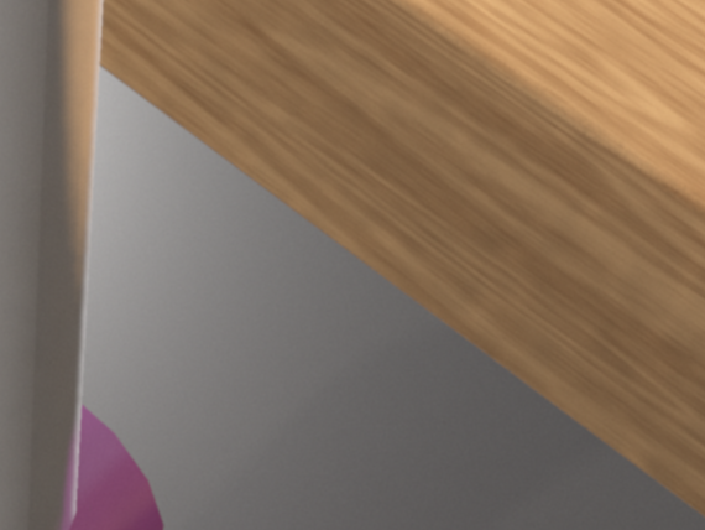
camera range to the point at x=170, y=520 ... 133.3cm
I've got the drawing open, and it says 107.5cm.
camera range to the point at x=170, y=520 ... 107.5cm
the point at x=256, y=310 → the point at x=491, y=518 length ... 10.2cm
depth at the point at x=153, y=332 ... 112.6cm
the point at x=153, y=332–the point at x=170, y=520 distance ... 7.1cm
